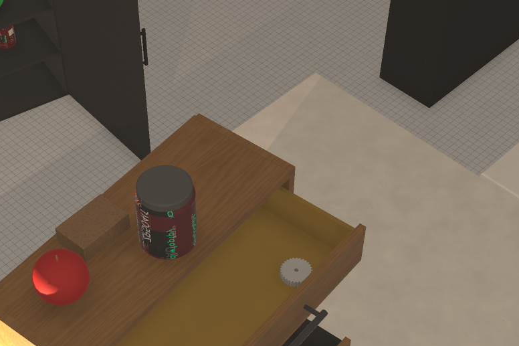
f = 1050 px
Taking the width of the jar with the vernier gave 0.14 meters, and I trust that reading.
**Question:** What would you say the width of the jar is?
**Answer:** 0.14 meters

